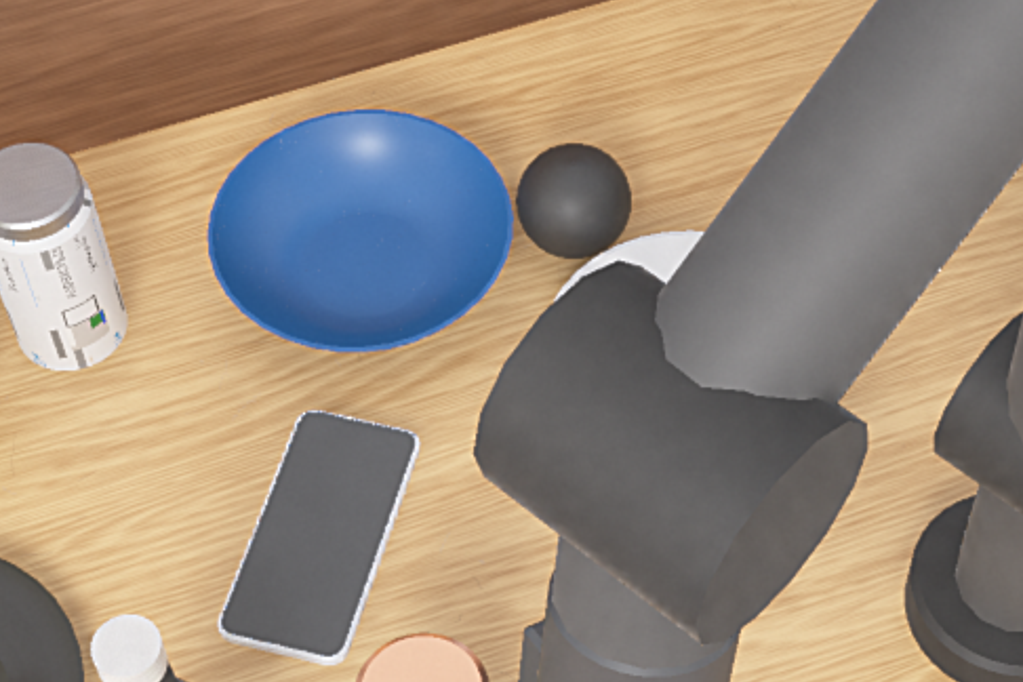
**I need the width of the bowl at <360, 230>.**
Around 0.18 metres across.

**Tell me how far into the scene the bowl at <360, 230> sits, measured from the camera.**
The depth is 1.36 metres.

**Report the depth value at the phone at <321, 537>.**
Depth: 1.24 metres.

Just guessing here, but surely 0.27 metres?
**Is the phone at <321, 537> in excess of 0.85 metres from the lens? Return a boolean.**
True

